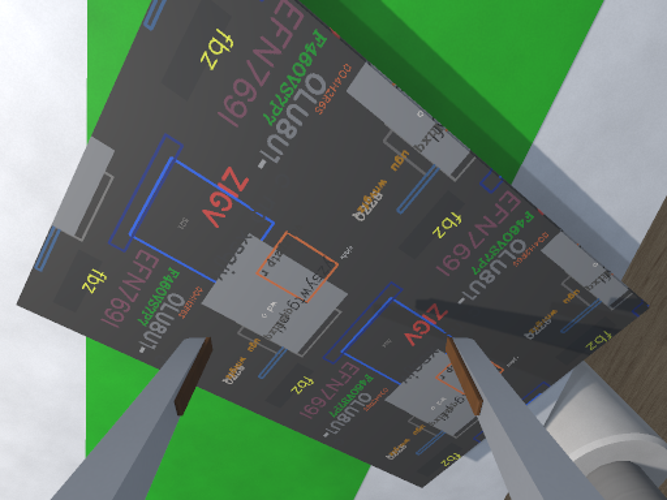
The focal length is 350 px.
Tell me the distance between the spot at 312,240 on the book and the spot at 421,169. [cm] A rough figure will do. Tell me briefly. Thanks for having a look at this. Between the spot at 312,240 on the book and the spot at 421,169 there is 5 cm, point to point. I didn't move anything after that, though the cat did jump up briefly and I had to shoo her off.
Straight line: 5 cm.
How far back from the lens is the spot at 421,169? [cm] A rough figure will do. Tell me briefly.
It's 13 cm away.
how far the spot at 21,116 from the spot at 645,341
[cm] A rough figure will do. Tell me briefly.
I get 141 cm.
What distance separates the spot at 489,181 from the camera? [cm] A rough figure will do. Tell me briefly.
The camera is 13 cm from the spot at 489,181.
